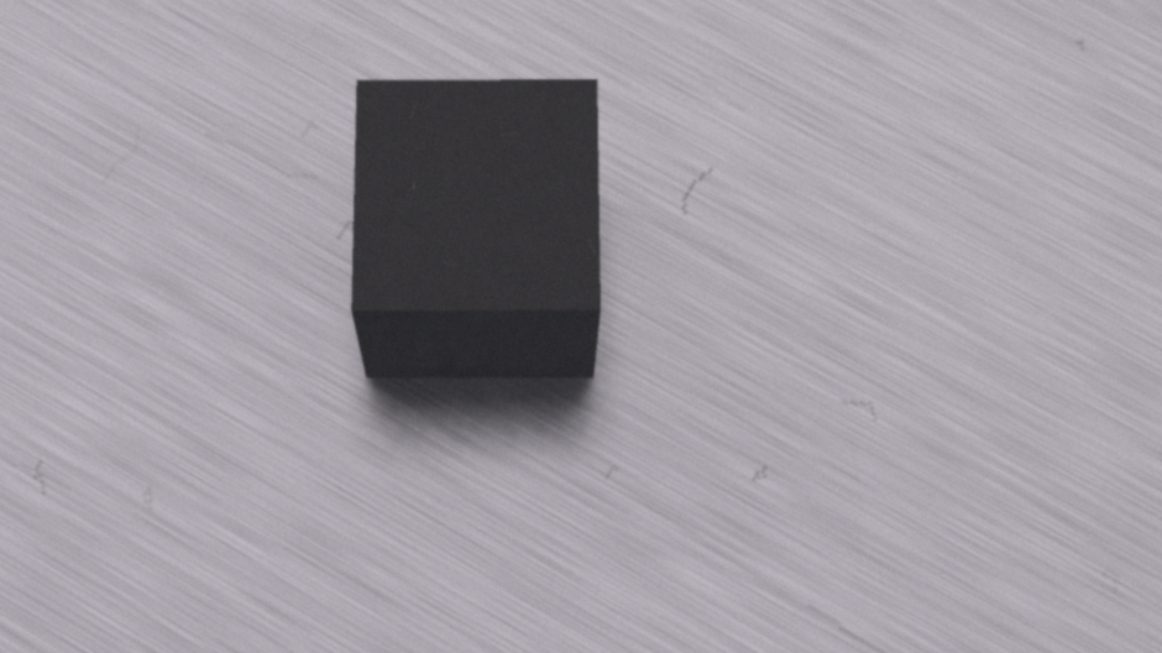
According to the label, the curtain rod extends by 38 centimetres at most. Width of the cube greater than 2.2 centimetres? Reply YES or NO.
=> YES.
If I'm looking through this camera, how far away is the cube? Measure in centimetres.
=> It's roughly 34.7 centimetres from the lens.
